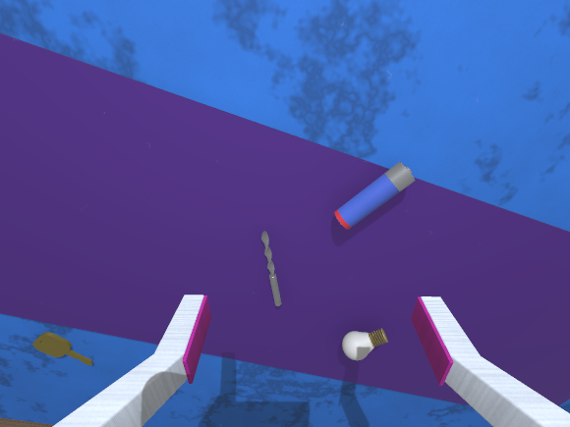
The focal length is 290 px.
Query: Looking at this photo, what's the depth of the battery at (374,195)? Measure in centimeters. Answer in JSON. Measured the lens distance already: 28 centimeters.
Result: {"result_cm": 28}
